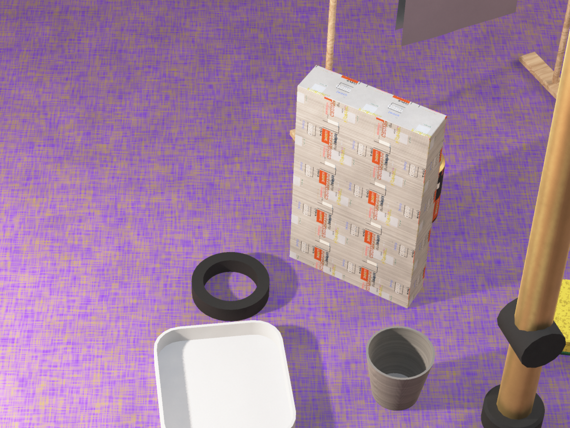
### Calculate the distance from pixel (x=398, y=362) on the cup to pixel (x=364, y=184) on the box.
Roughly 24 centimetres in a straight line.

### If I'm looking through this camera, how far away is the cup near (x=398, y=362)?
Maybe 198 centimetres.

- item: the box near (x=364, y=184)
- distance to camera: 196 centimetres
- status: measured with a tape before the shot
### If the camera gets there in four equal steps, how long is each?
That comes to 49 centimetres.

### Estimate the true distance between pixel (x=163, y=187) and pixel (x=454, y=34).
It comes to 60 centimetres.

